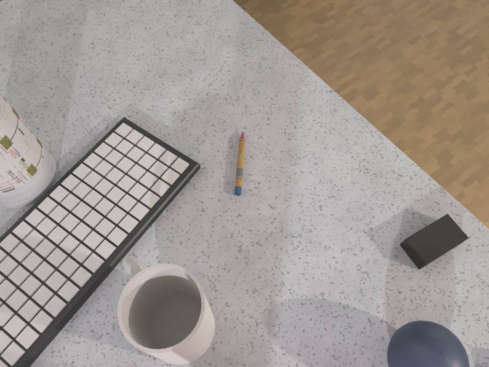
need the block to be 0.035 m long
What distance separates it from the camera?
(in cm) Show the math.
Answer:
Real size ≈ 6.7 cm
Opposite edges: (408, 256), (458, 225)
Size in the image = √((458 − 408)² + (256 − 225)²) = 59 px
Focal length ≈ 410 px
Depth = focal length × real size / size in the image = 410 × 6.7 / 59 = 46.6 cm
